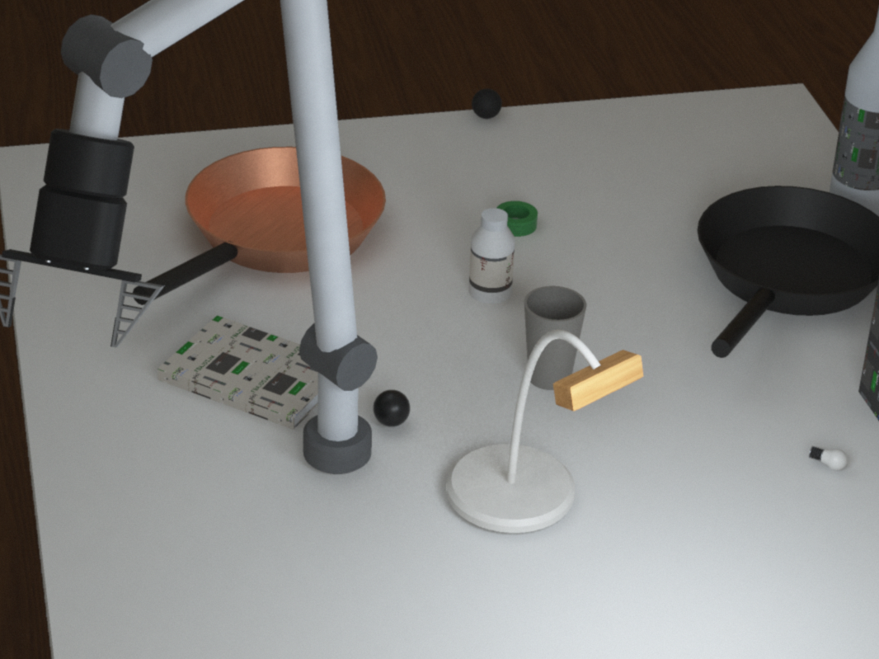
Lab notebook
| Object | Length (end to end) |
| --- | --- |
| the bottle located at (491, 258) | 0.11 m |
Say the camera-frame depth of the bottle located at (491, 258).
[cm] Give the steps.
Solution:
Physical size = 11.0 cm (given)
Edges: (489, 303), (494, 209)
Size in the image = sqrt((494 - 489)^2 + (303 - 209)^2) = 94 px
Focal length ≈ 2160 px
Distance from the camera = focal length * physical size / size in the image = 2160 * 11.0 / 94 = 252.8 cm
